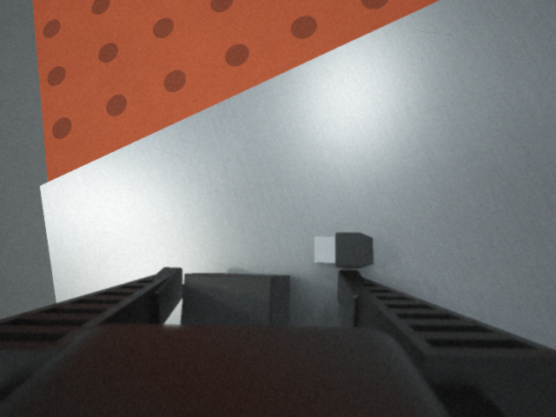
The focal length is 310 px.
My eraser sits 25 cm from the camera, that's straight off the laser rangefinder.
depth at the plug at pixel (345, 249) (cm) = 14.8
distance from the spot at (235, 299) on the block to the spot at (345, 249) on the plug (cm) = 5.7
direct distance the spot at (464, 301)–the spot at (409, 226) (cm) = 4.2
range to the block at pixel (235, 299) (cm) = 12.8
